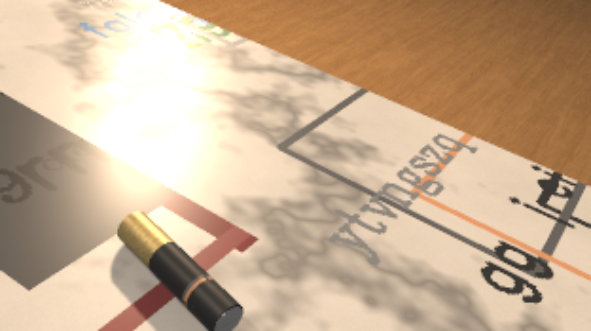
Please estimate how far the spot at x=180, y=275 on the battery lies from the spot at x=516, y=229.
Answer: 13cm
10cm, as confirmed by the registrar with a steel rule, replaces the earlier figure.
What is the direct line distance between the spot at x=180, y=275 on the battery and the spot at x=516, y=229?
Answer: 10cm
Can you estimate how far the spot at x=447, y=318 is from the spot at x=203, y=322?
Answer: 6cm
